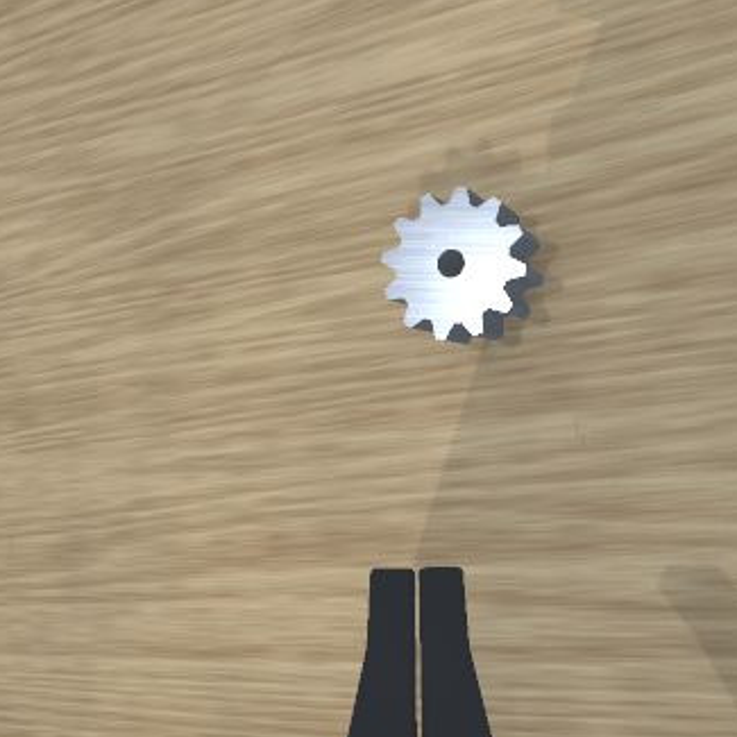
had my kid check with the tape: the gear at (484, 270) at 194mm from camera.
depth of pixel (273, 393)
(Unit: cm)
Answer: 24.3 cm
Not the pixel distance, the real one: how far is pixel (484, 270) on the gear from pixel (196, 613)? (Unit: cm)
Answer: 14.7 cm
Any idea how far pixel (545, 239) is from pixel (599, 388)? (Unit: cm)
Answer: 4.3 cm
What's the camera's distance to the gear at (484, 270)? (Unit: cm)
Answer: 19.4 cm
